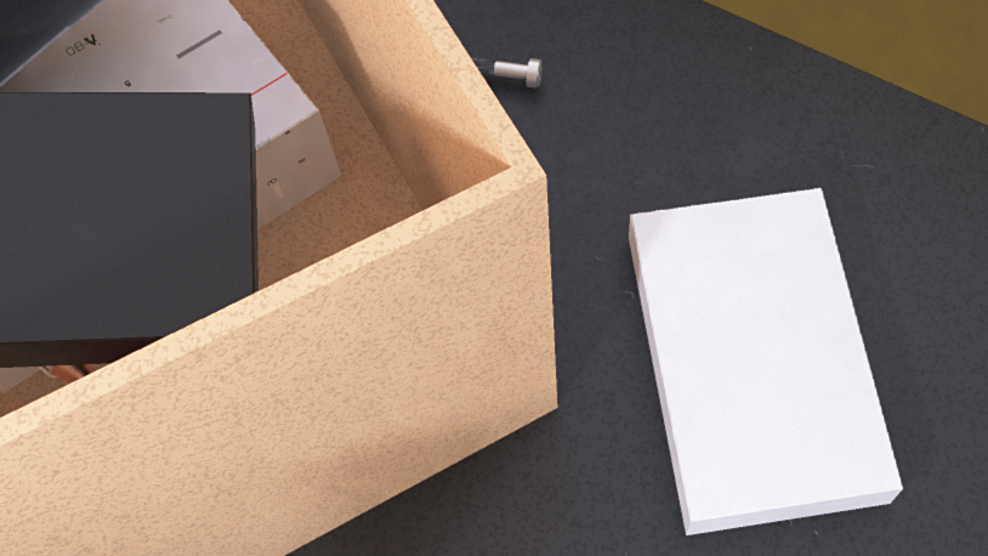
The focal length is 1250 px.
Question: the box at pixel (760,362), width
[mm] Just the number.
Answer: 97

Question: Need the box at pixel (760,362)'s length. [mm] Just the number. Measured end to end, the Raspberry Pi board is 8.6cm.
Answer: 156

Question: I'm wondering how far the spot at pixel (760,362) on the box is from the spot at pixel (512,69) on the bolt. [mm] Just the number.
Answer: 210

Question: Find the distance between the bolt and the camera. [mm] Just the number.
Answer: 660

